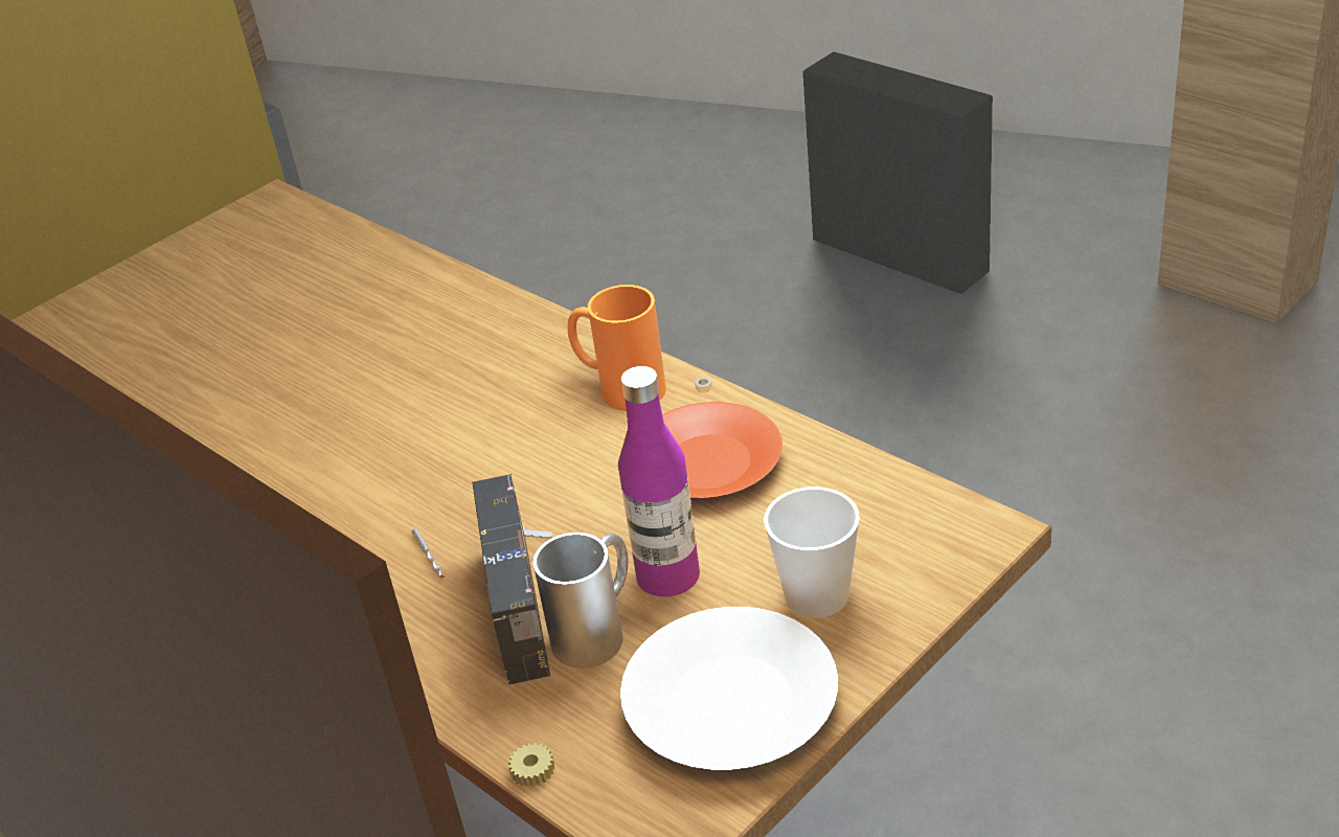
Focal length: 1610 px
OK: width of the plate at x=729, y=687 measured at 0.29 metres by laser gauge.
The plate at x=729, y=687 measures 0.29 metres across.
